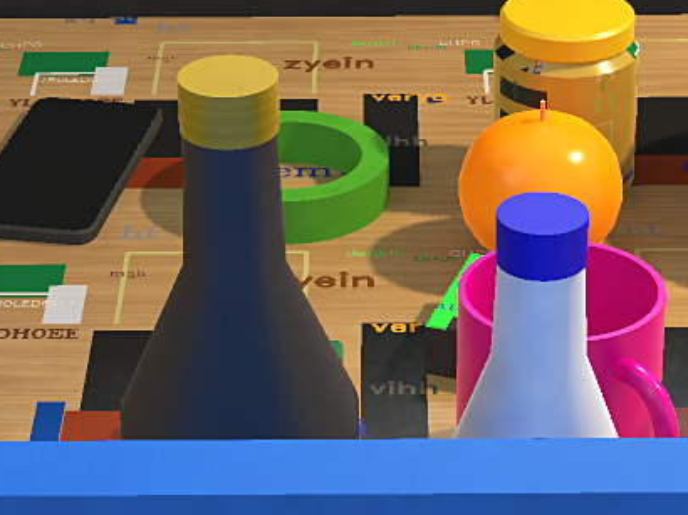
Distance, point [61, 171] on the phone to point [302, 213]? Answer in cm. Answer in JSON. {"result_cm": 14.2}
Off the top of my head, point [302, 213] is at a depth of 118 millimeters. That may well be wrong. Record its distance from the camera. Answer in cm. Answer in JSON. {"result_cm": 133.5}
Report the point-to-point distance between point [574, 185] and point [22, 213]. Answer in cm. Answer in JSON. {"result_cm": 28.2}
